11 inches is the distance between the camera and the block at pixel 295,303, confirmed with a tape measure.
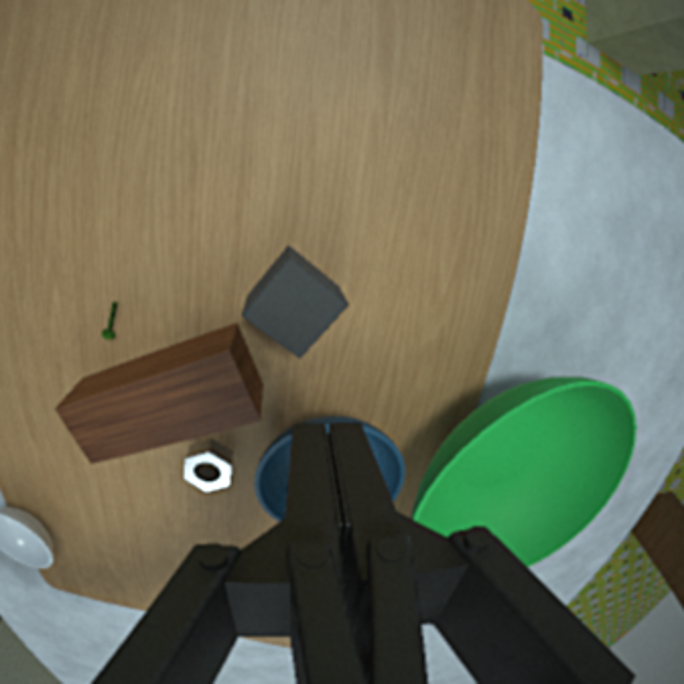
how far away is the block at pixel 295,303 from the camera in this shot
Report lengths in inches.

You said it's 11 inches.

